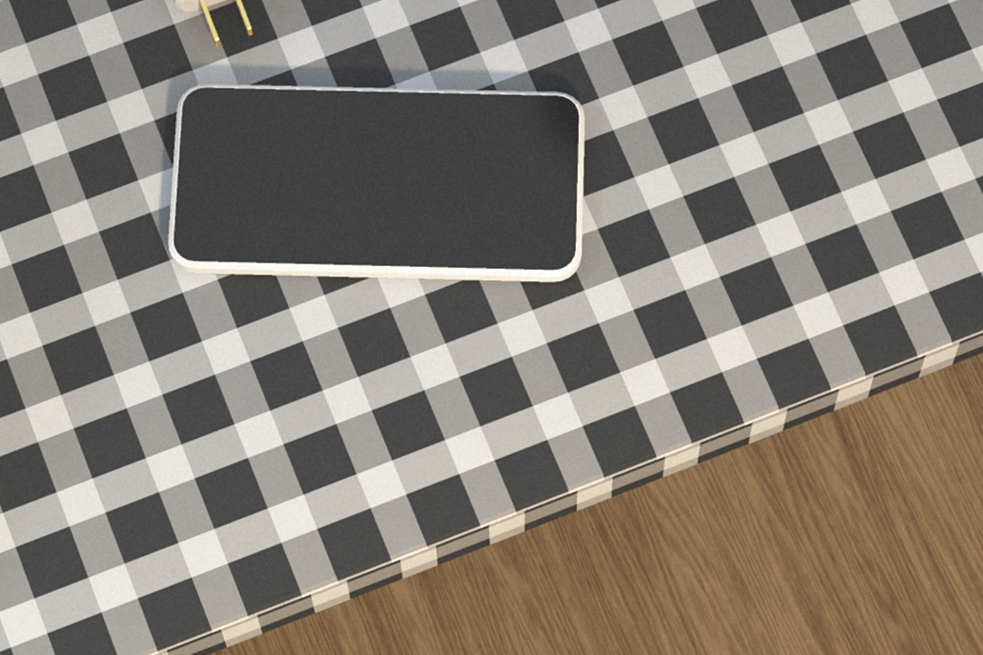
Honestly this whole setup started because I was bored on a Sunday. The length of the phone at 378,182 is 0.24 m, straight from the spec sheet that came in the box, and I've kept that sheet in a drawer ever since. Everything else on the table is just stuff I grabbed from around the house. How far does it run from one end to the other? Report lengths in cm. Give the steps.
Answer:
True span = 24.0 cm, as given
There's nothing to calculate: the length is 24.0 cm.
